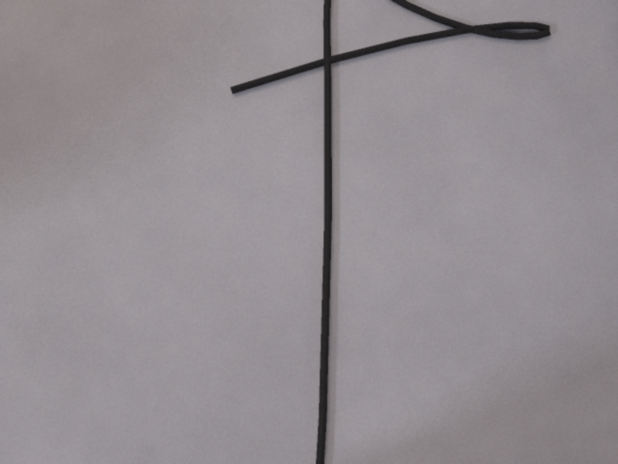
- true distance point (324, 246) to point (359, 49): 84 mm
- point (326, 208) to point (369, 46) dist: 71 mm
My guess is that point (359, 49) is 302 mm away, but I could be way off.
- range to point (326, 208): 300 mm
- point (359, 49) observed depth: 318 mm
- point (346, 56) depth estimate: 317 mm
